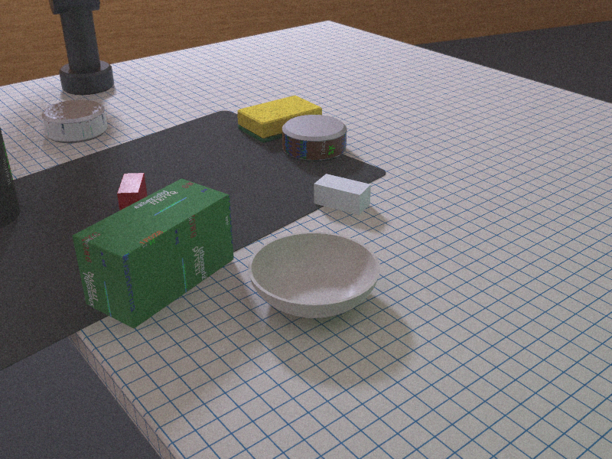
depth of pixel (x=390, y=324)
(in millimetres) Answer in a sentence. Relative to the camera, pixel (x=390, y=324) sits at a depth of 594 millimetres.
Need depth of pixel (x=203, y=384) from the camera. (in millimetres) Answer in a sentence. Pixel (x=203, y=384) has a depth from the camera of 531 millimetres.
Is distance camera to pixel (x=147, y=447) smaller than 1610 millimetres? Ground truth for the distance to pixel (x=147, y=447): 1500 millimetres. Yep
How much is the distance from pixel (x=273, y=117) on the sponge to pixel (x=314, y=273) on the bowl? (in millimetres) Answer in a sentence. The distance from pixel (x=273, y=117) on the sponge to pixel (x=314, y=273) on the bowl is 352 millimetres.
